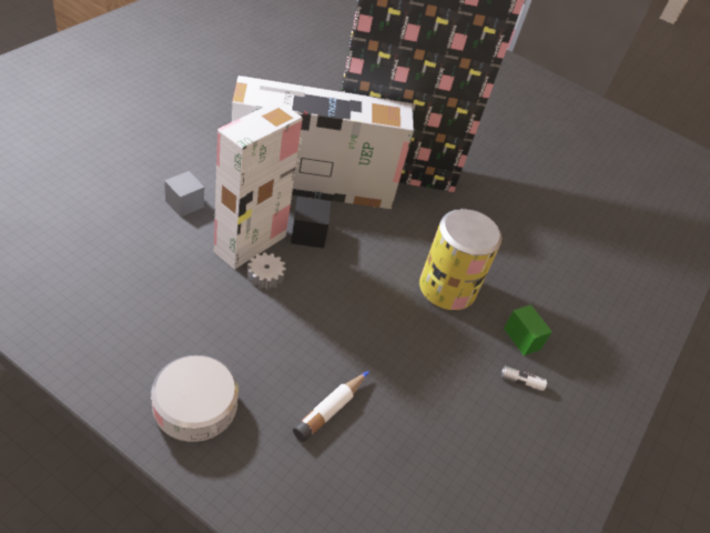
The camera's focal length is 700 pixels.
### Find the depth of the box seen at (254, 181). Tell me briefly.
770 mm or so.

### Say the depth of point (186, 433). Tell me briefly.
677 mm, roughly.

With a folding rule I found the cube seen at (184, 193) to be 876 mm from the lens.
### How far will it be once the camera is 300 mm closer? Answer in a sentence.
Going by the figure you gave, it's 576 mm.

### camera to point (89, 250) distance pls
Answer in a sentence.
It's 835 mm away.

